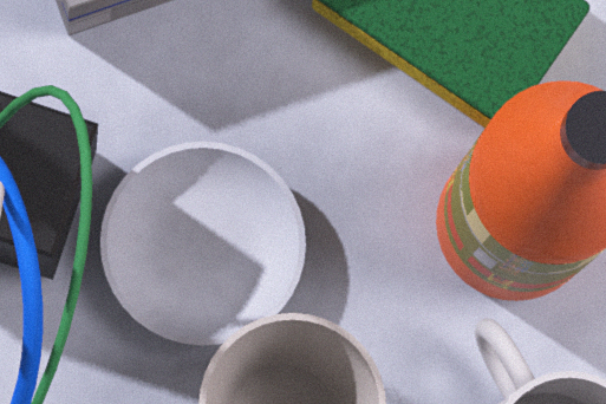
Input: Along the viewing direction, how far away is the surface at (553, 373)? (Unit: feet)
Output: 5.9
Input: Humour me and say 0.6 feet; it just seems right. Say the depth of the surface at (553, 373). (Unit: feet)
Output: 5.9
